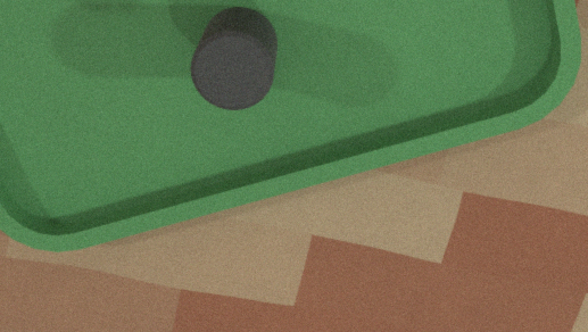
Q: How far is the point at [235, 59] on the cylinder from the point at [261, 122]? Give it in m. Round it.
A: 0.05 metres.
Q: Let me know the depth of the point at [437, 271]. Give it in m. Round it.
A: 0.31 metres.
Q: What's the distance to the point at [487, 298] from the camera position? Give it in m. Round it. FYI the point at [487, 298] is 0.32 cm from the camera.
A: 0.32 cm can't be right. It looks like about 0.32 metres.
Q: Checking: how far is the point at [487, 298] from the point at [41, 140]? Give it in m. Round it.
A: 0.17 metres.
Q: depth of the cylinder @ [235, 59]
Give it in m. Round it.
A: 0.24 metres.
